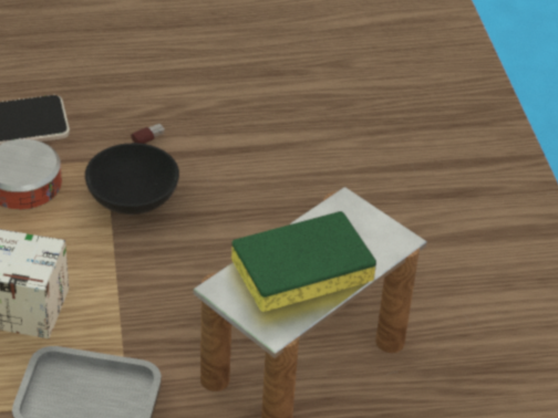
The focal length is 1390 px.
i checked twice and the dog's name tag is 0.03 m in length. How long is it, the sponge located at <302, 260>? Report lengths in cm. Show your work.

Depth ≈ 122.8 cm
Opposite edges: (242, 277), (363, 243)
Apparent size = √((363 − 242)² + (277 − 243)²) = 126 px
Physical size = depth × apparent size / focal length = 122.8 × 126 / 1390 = 11.1 cm
